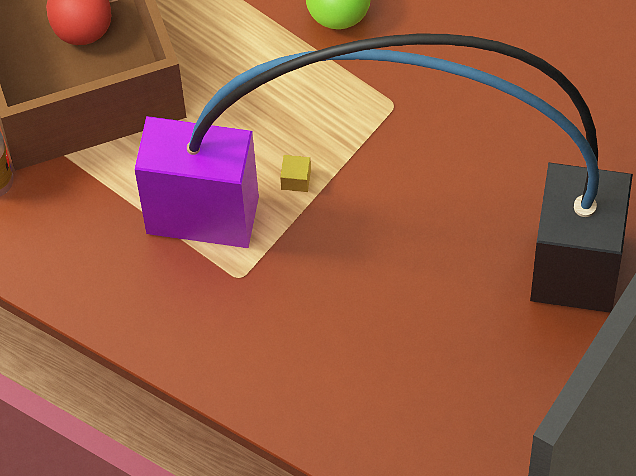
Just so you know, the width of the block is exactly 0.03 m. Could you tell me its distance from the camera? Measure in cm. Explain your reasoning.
Physical size = 3.0 cm, as given
Endpoints: (281, 172), (309, 174)
Size in pixels = sqrt((309 - 281)**2 + (174 - 172)**2) = 28 px
Focal length ~ 2660 px
Distance = focal length * physical size / size in pixels = 2660 * 3.0 / 28 = 285.0 cm
